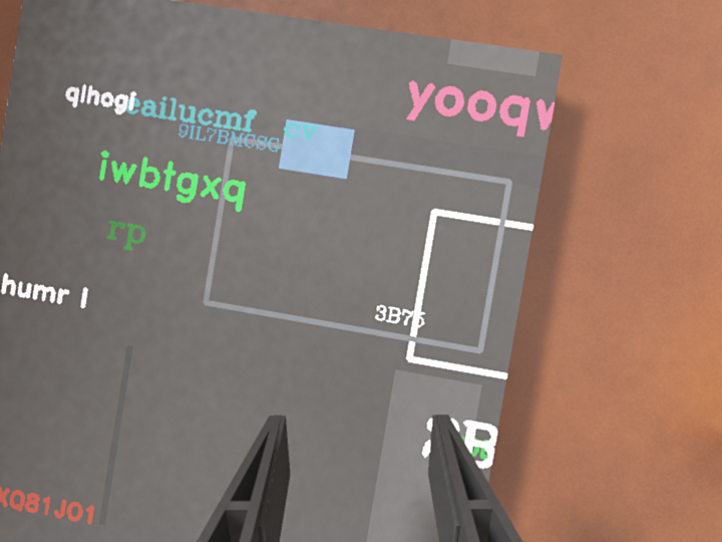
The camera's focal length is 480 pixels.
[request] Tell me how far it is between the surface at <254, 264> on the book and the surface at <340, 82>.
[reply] 2.4 in
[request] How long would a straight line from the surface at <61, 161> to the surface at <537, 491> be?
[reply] 7.3 in
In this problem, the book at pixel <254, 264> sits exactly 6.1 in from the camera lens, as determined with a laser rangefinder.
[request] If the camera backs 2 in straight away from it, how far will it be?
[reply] 8.1 in
